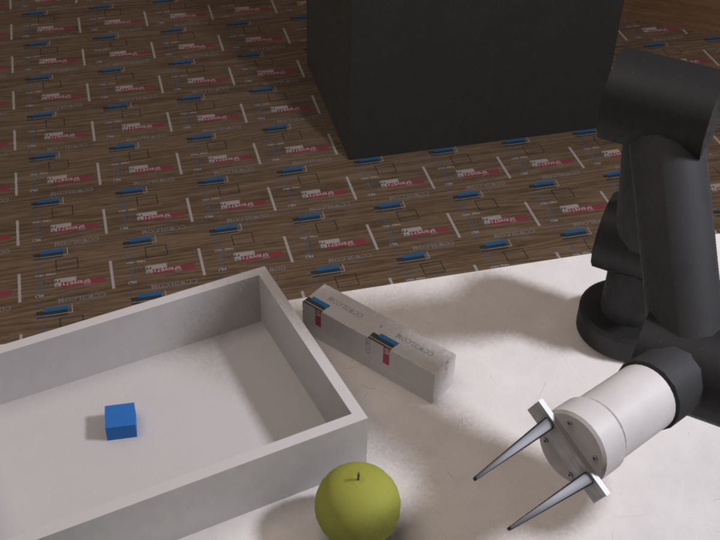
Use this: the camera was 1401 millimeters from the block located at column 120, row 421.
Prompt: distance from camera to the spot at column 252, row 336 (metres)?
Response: About 1.56 m

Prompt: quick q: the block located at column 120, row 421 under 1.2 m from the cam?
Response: No

